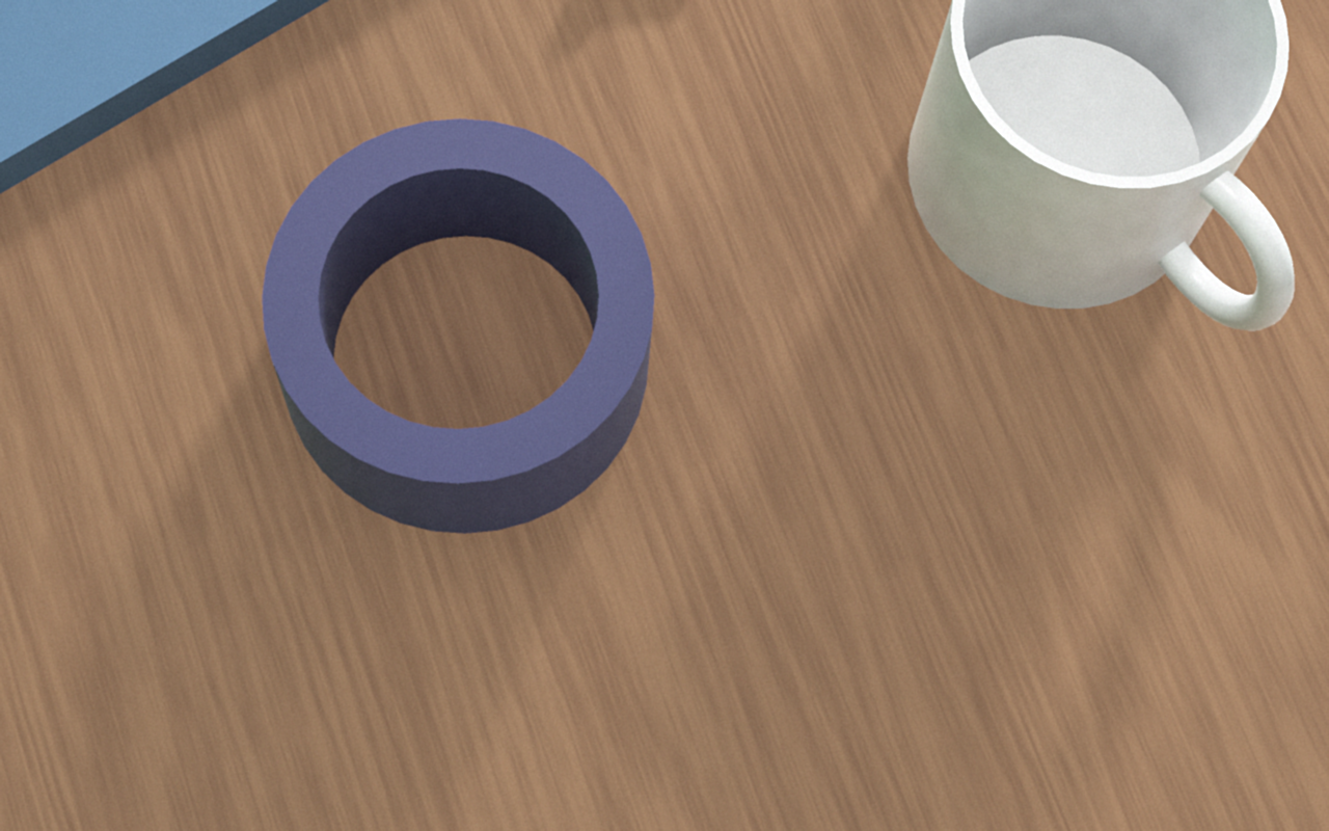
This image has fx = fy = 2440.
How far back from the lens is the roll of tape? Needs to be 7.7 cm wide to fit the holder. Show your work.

Real size ≈ 10.5 cm
Endpoints: (263, 310), (650, 340)
Apparent size = √((650 - 263)² + (340 - 310)²) = 388 px
Distance from the camera = focal length × real size / apparent size = 2440 × 10.5 / 388 = 66.0 cm
